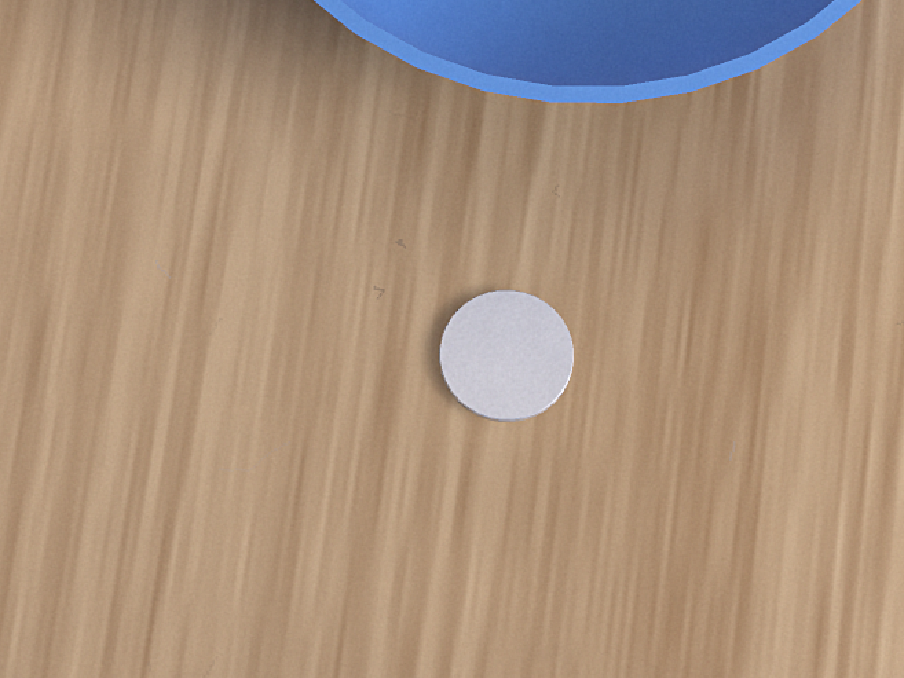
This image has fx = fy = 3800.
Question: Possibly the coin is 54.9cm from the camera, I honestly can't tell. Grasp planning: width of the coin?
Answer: 2.4cm.

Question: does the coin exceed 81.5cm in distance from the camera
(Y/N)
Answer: N.

